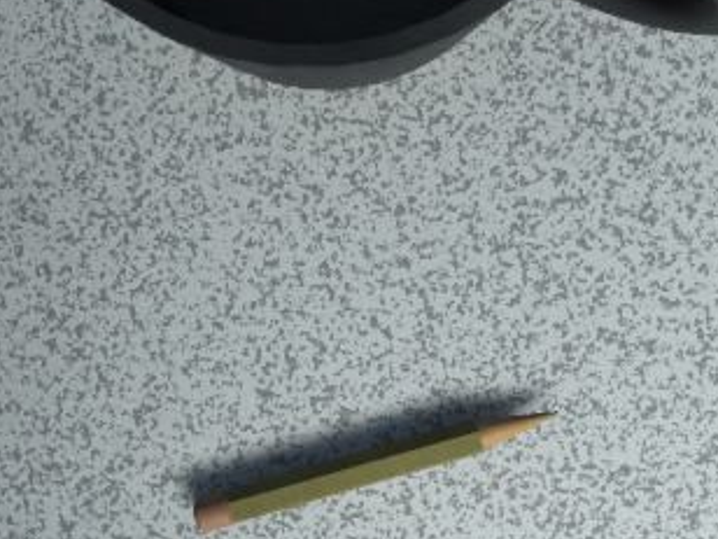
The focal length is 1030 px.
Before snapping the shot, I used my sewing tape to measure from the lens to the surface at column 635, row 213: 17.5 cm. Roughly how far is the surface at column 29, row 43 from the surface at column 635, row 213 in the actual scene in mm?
It comes to 107 millimetres.
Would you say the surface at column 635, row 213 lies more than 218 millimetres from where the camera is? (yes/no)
No.
